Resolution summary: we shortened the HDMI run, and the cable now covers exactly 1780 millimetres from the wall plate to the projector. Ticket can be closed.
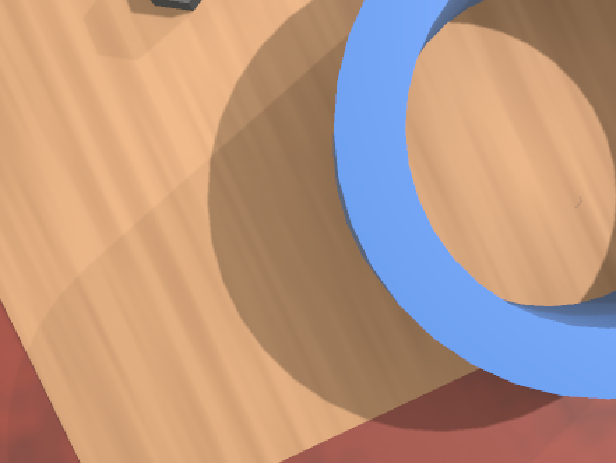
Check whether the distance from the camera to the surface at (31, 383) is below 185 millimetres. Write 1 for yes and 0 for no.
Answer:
0
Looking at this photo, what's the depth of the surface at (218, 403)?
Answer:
227 millimetres
